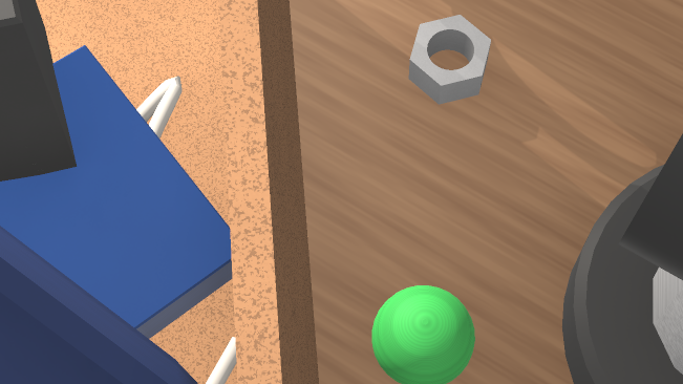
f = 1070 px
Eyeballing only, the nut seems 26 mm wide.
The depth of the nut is 475 mm.
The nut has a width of 32 mm.
